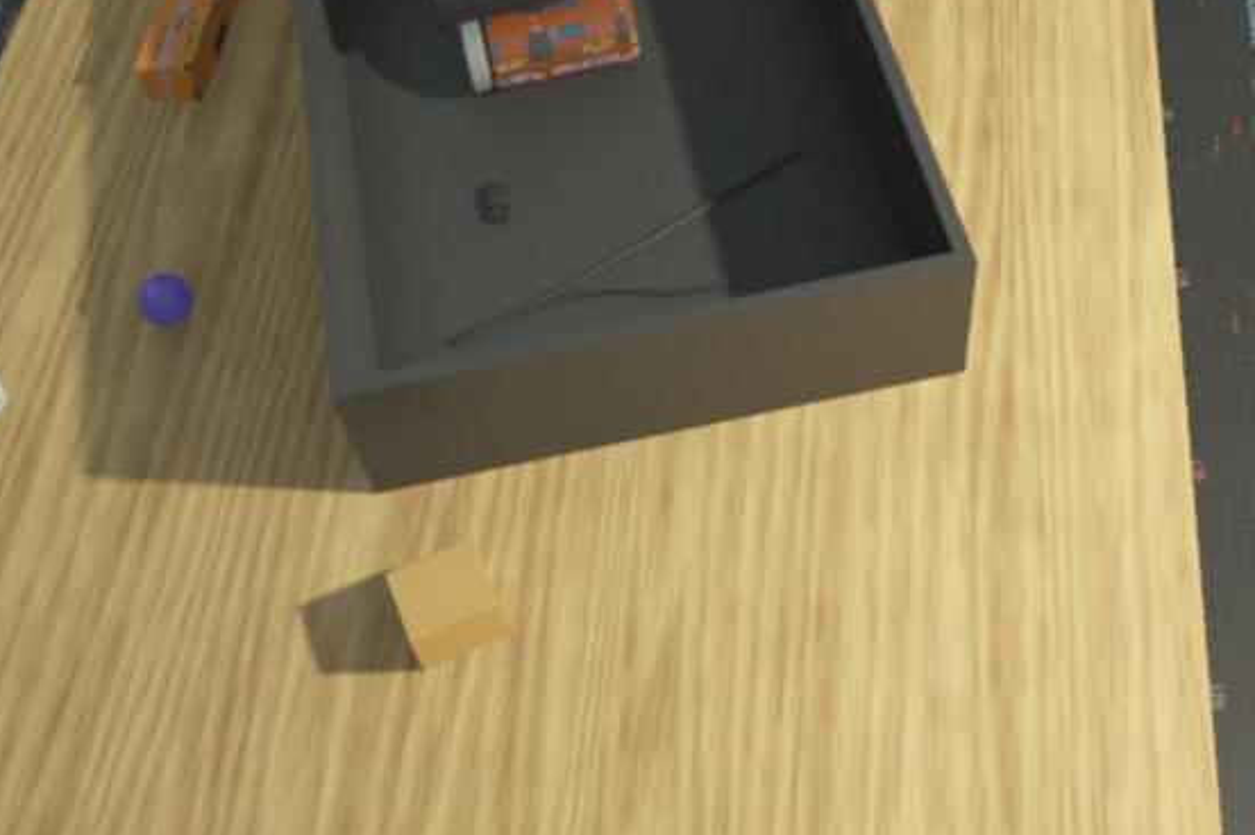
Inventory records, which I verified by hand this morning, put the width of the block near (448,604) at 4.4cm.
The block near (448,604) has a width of 4.4cm.
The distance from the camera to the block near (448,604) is 78.1cm.
